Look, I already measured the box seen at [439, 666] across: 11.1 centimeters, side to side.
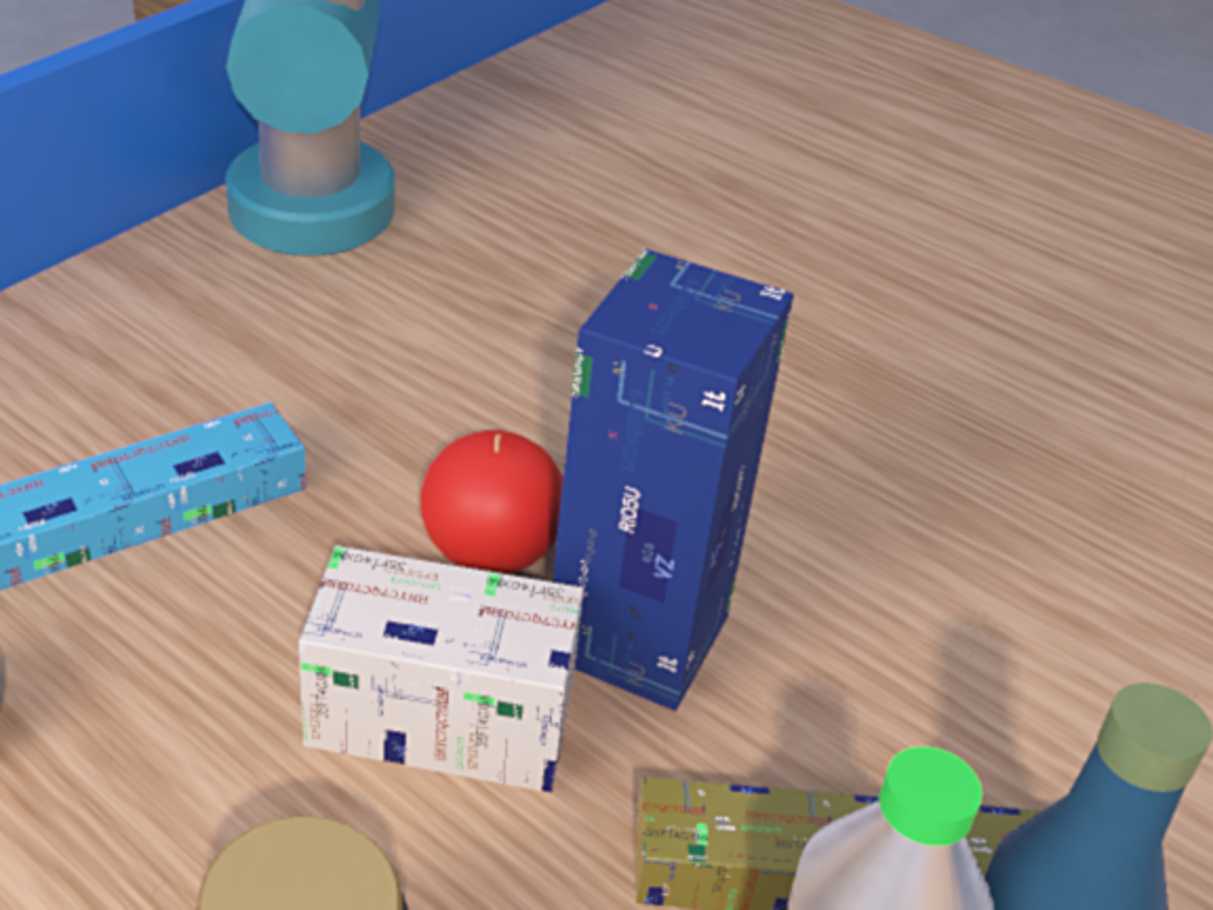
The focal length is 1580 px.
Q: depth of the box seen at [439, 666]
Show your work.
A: Real span ≈ 11.1 cm (given)
Endpoints: (299, 644), (569, 690)
Apparent span = √((569 - 299)² + (690 - 644)²) = 274 px
Distance from the camera = focal length × real span / apparent span = 1580 × 11.1 / 274 = 64.0 cm
